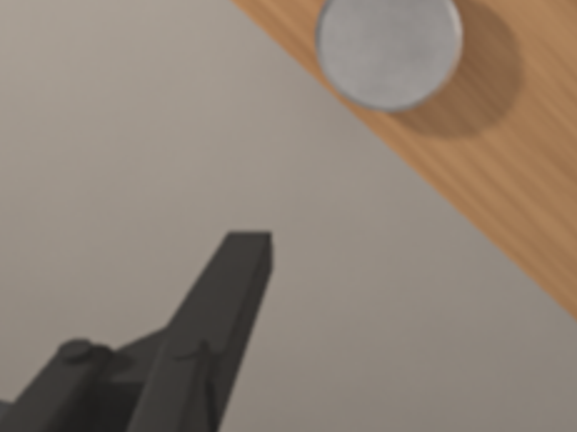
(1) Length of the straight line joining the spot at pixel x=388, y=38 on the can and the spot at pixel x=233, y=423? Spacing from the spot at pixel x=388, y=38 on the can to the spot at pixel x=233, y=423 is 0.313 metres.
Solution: 0.313 metres
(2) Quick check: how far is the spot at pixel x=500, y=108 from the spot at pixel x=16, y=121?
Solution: 0.312 metres
